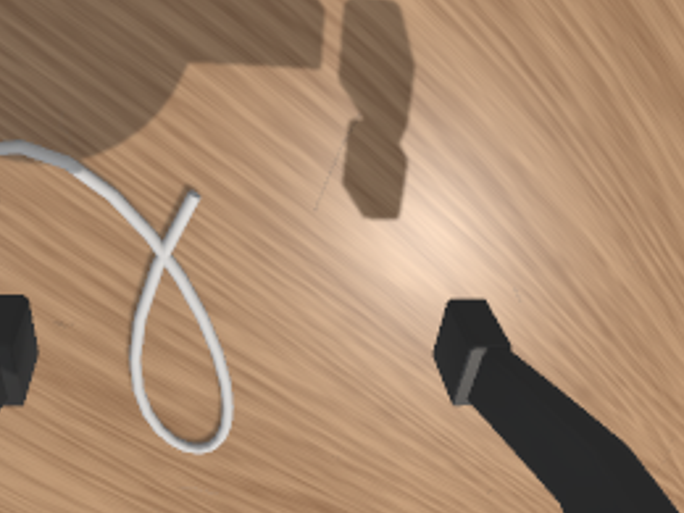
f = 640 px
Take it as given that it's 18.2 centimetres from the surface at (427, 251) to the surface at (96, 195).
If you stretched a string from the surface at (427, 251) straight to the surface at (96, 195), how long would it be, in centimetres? 18.2 centimetres
